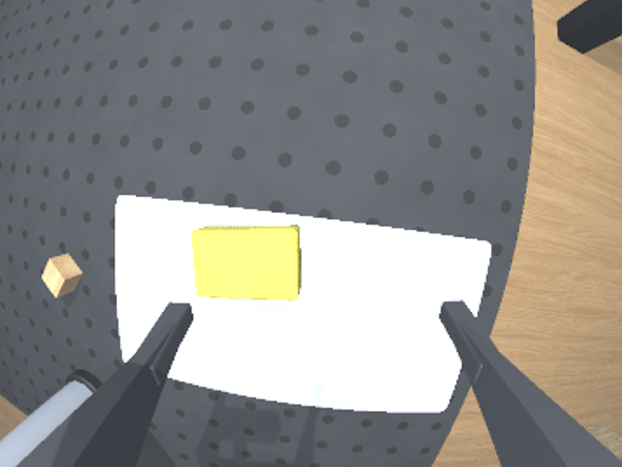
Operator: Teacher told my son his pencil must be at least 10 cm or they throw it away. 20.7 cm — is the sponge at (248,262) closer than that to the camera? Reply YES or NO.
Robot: NO
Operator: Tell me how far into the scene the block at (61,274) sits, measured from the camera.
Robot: about 30.2 cm
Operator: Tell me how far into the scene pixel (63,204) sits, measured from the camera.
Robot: about 32.7 cm
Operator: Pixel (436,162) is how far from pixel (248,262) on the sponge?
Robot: about 21.1 cm
